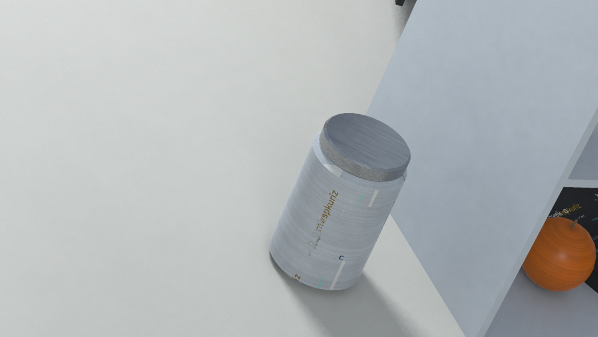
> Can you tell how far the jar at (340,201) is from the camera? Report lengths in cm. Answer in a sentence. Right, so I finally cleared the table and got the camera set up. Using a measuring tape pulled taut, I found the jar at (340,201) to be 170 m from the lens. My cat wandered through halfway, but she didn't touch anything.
I think there's been a mix-up: it looks like 174 cm, not 170 m.
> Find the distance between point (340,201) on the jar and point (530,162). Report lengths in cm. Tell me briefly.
Roughly 17 cm.
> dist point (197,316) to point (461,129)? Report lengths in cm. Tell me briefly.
31 cm
